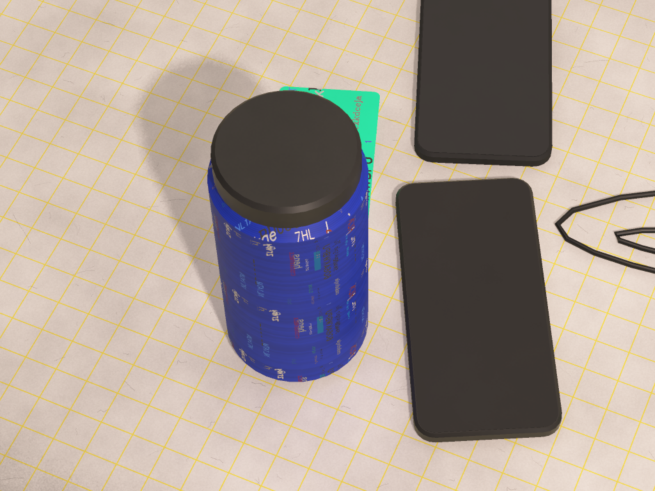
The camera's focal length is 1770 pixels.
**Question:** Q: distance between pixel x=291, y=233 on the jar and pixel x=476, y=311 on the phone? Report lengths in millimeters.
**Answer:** roughly 155 millimetres

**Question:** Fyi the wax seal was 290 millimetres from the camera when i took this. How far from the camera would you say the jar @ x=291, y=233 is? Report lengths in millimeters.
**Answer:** roughly 741 millimetres

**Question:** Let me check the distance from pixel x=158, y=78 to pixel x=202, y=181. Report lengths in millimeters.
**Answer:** roughly 73 millimetres

